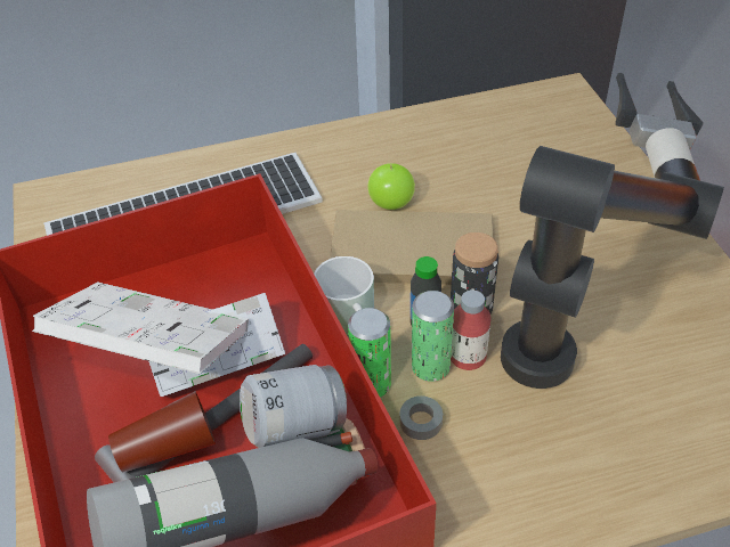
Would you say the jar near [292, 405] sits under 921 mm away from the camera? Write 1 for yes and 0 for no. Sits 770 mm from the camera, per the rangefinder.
1
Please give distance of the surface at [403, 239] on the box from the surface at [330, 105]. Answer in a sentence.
The direct distance between the surface at [403, 239] on the box and the surface at [330, 105] works out to 1538 mm.
